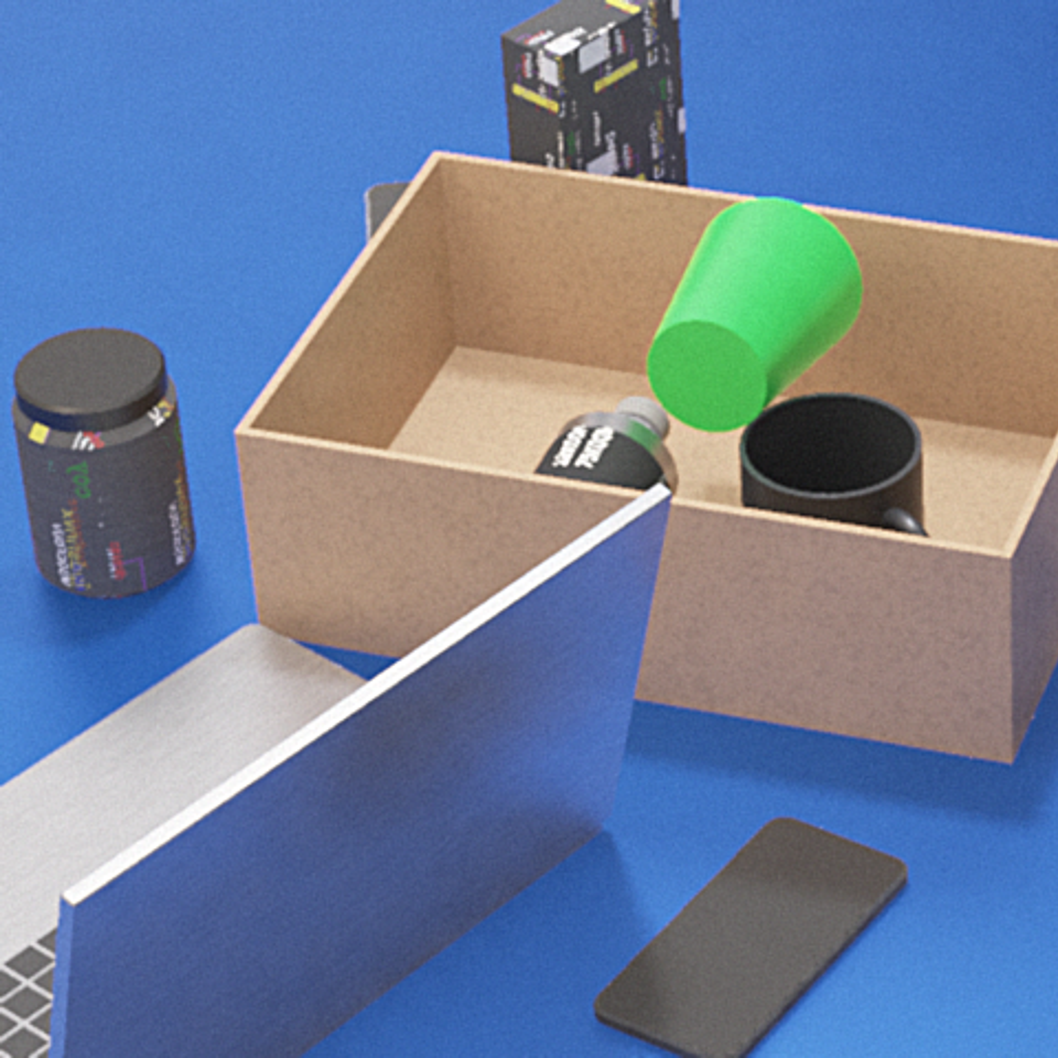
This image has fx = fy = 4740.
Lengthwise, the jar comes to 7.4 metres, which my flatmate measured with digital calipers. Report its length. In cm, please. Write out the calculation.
7.4 metres can't be right, so I'll go by the picture.
Depth ~ 231.5 cm
Opposite edges: (82, 330), (123, 596)
Apparent span = sqrt((123 - 82)**2 + (596 - 330)**2) = 269 px
Real span = depth * apparent span / focal length = 231.5 * 269 / 4740 = 13.1 cm
